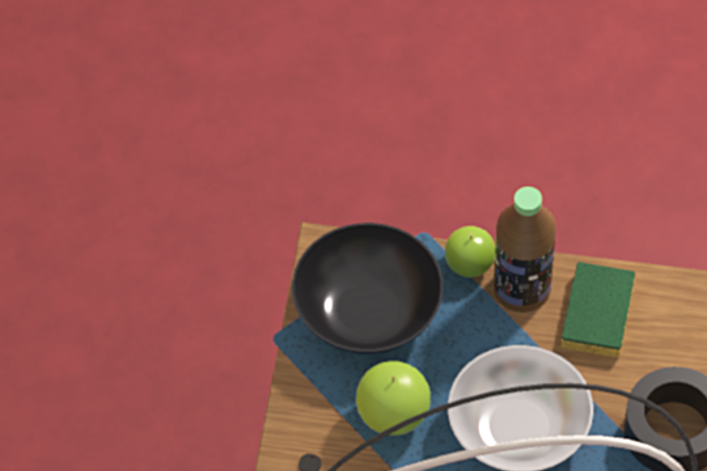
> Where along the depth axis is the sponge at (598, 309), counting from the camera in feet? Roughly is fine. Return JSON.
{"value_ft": 12}
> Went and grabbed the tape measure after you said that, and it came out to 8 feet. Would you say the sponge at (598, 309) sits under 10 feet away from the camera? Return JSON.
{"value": true}
